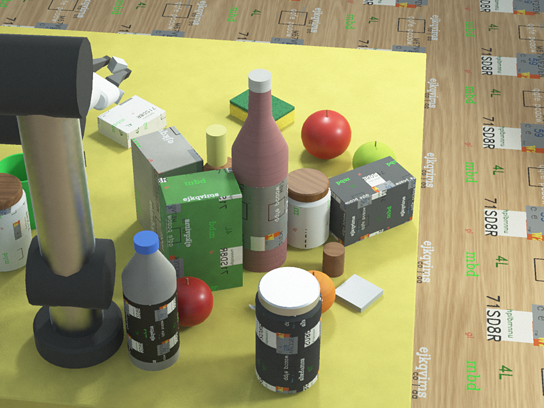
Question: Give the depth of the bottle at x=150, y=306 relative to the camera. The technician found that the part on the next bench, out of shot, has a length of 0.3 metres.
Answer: It's about 1.5 metres away.

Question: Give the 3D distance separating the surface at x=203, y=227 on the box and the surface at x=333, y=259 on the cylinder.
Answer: About 0.2 metres apart.

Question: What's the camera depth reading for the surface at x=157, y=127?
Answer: Roughly 2 metres from the viewpoint.

